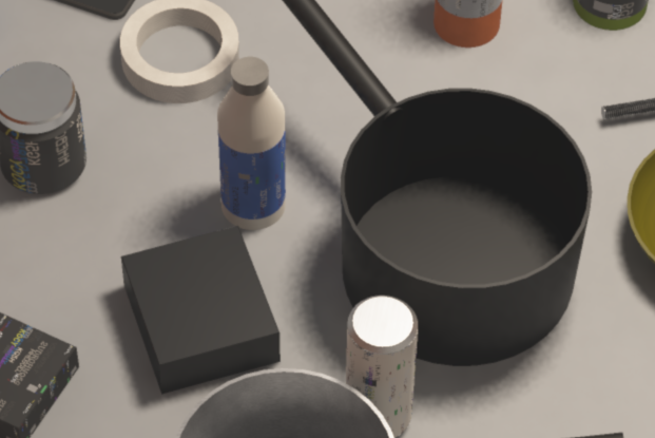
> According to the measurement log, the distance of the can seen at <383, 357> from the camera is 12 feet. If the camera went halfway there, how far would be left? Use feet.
6
